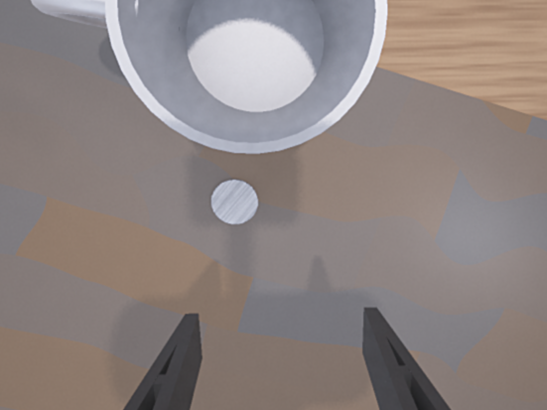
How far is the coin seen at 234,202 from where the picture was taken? 22.9 cm
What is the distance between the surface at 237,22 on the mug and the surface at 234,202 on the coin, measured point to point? 9.1 cm
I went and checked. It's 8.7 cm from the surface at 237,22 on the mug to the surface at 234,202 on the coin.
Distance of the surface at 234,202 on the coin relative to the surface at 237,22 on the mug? 8.7 cm
